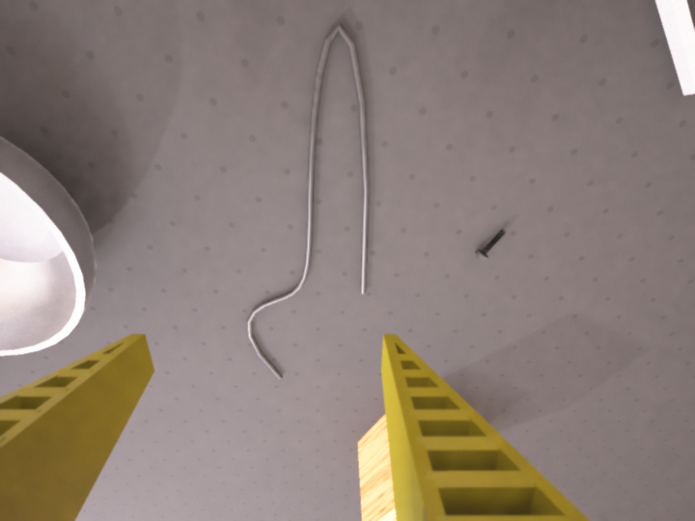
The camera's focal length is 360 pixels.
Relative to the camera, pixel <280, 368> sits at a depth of 9.7 inches.
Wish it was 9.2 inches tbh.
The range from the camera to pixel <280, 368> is 9.7 inches.
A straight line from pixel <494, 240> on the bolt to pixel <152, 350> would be 8.6 inches long.
